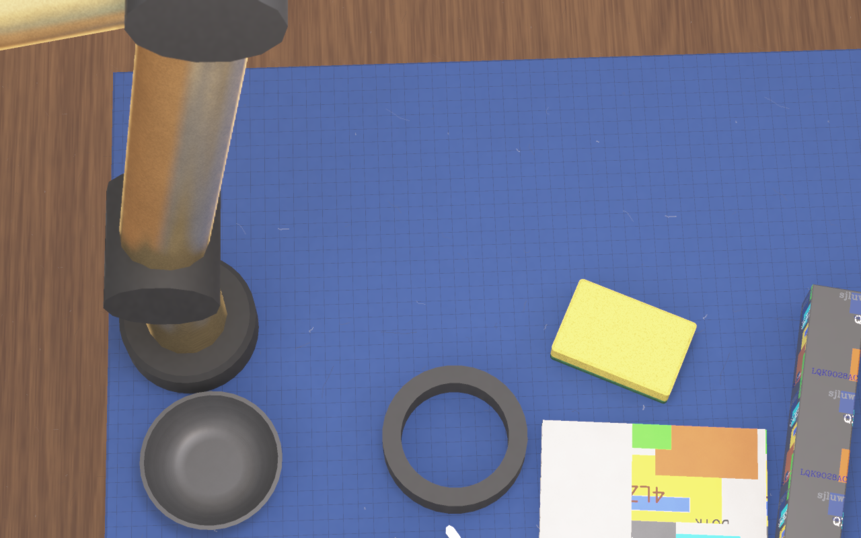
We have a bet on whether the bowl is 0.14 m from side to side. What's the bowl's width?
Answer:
about 0.1 m
